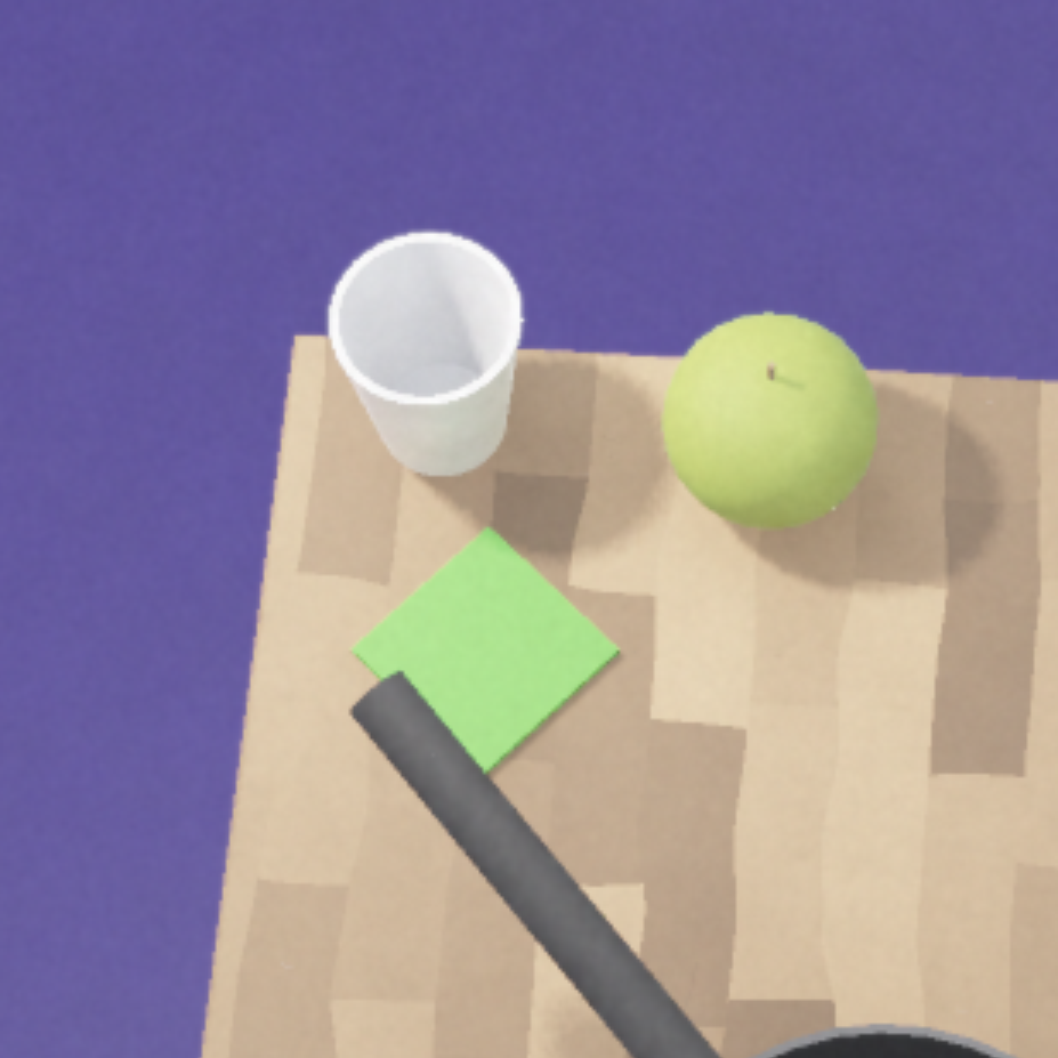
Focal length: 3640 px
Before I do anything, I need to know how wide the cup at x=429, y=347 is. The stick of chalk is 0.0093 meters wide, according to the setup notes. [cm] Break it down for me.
Depth: about 129.2 cm
Endpoints: (337, 354), (515, 354)
Span in the image = 515 - 337 = 178 px
Physical span = depth * span in the image / focal length = 129.2 * 178 / 3640 = 6.3 cm
